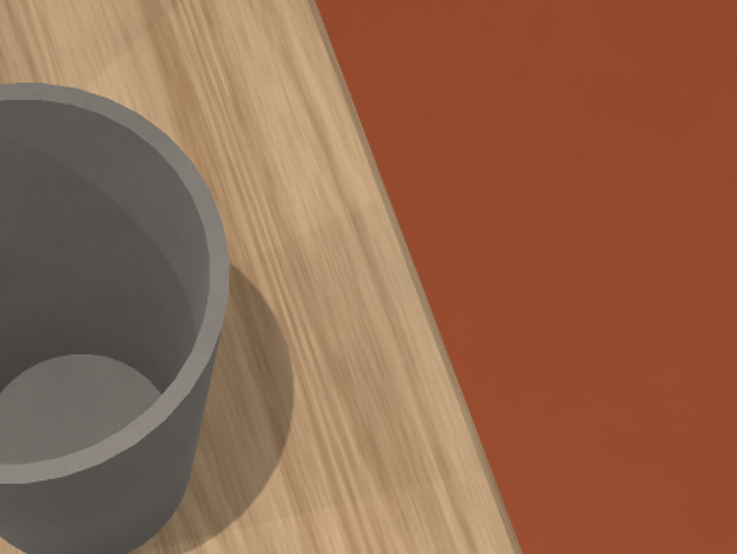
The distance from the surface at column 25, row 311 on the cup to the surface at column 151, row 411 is 9 centimeters.
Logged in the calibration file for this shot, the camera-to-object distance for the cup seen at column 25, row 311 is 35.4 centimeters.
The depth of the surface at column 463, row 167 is 141.8 centimeters.
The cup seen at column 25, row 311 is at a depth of 35.4 centimeters.
